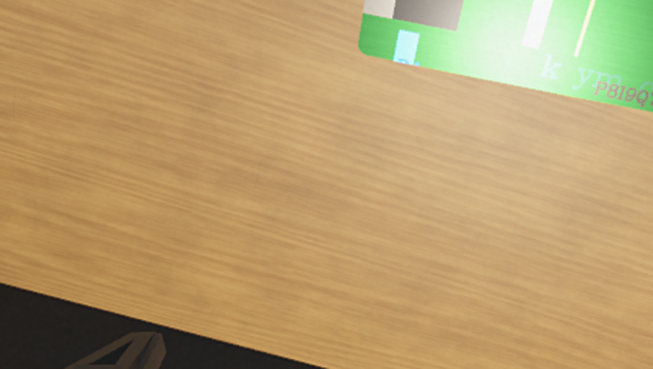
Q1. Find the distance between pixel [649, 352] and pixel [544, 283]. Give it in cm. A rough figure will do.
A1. 12

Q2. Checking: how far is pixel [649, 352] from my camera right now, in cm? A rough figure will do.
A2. 61

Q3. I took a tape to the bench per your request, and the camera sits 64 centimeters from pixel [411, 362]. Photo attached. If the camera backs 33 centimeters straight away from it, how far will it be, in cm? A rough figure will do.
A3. 97

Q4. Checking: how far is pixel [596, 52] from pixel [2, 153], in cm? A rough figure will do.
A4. 45

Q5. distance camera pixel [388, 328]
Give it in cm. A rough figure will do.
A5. 63

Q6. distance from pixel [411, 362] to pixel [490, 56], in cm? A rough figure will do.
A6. 28

